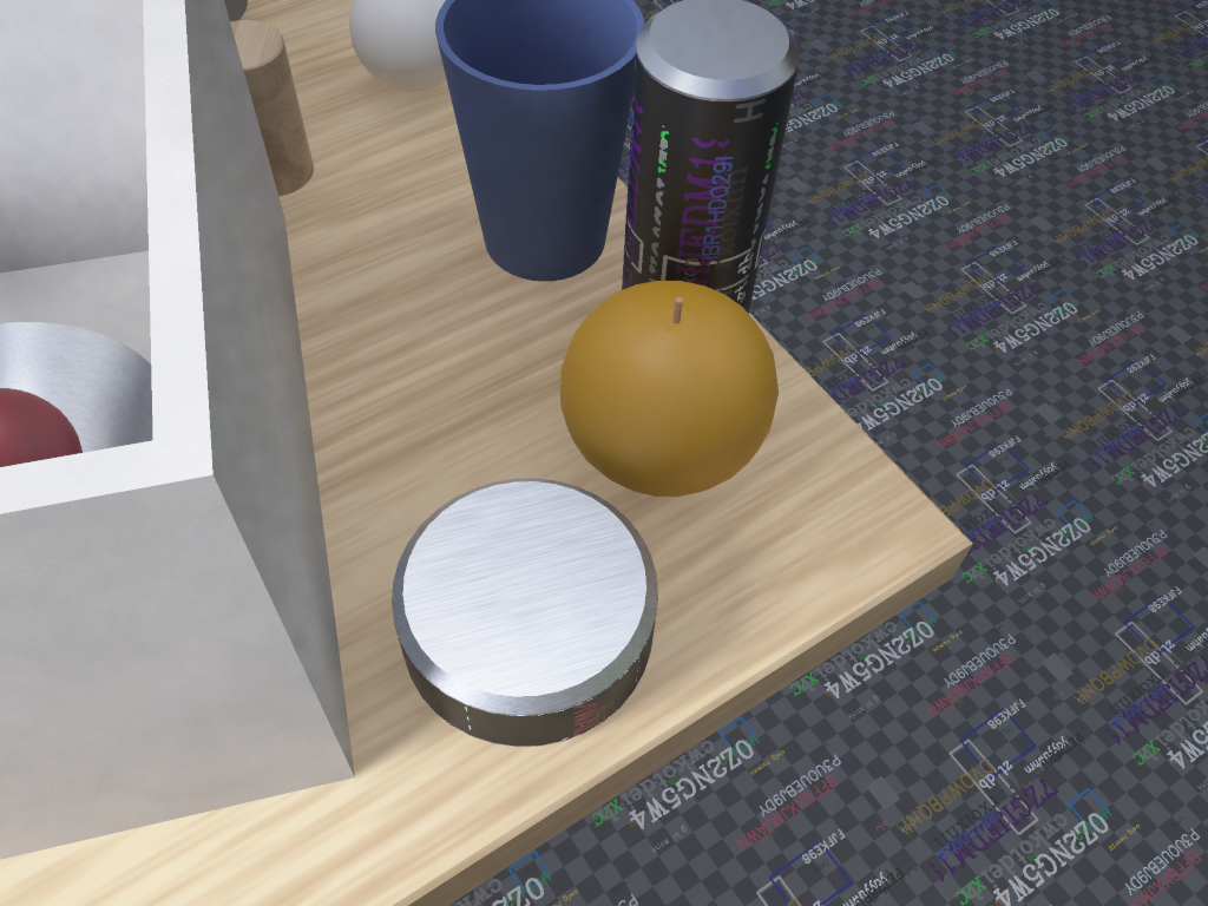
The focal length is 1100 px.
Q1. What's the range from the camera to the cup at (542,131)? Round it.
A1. 40 cm

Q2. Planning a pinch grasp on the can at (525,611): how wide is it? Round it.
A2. 8 cm

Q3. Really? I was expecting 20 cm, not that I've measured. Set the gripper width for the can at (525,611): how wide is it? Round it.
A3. 8 cm

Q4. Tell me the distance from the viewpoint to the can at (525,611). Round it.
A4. 34 cm

